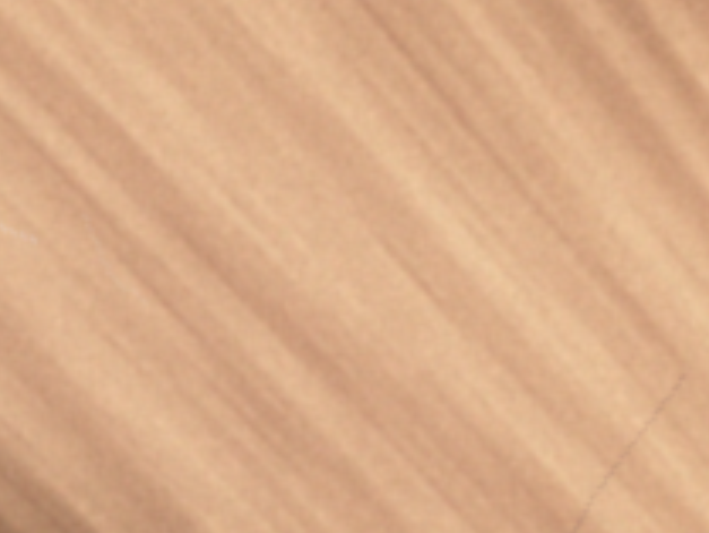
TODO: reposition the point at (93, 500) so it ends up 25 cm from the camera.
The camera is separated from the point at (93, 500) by 19.5 cm.
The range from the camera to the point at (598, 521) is 19.2 cm.
